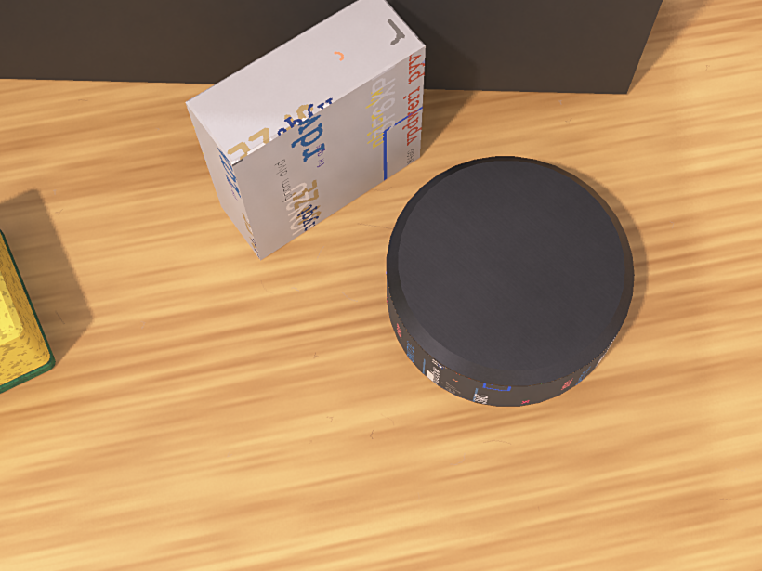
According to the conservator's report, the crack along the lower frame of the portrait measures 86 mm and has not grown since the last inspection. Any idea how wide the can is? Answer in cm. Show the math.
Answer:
Depth ≈ 36.0 cm
Edge pixels: (387, 281), (633, 281)
Span in pixels = 633 - 387 = 246 px
Focal length ≈ 1060 px
Physical span = depth × span in pixels / focal length = 36.0 × 246 / 1060 = 8.4 cm
